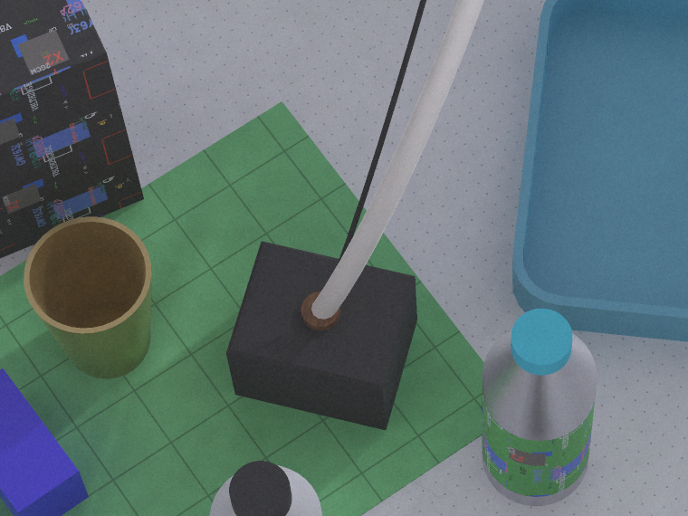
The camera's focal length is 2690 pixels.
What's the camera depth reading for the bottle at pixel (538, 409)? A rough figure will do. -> 133 centimeters
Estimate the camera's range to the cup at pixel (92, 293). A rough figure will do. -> 149 centimeters
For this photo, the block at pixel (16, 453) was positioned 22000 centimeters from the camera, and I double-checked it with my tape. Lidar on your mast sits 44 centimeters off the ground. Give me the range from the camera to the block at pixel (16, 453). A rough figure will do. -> About 143 centimeters, going by the photo. Is 22000 centimeters a typo?
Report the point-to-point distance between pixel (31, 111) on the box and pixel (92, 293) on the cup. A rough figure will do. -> 14 centimeters
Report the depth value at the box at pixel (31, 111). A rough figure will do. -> 140 centimeters
